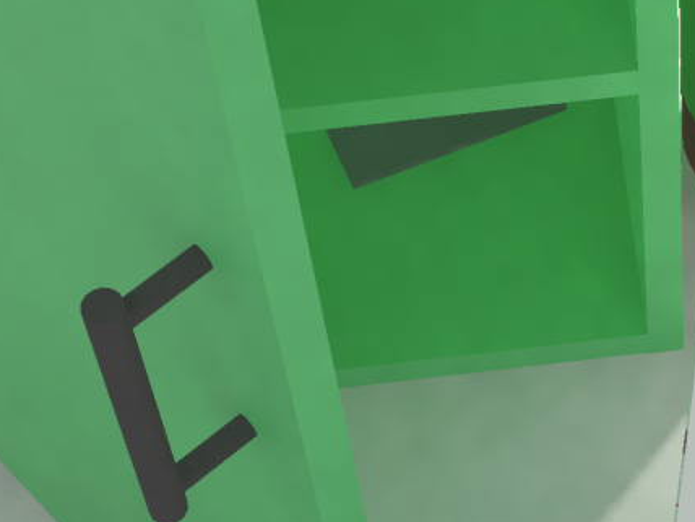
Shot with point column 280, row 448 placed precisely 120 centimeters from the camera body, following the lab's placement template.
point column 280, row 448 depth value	120 centimeters.
